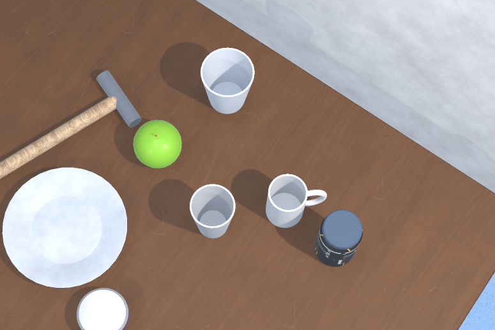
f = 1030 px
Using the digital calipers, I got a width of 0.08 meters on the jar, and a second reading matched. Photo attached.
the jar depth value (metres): 1.97
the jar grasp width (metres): 0.08
